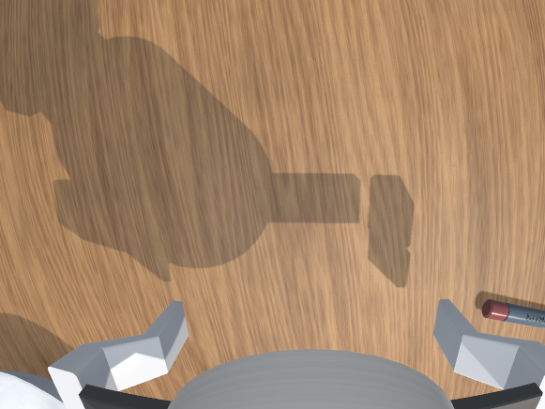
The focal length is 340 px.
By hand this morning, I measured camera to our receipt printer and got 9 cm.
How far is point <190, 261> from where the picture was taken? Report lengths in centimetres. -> 16 cm
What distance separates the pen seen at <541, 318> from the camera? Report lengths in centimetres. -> 13 cm
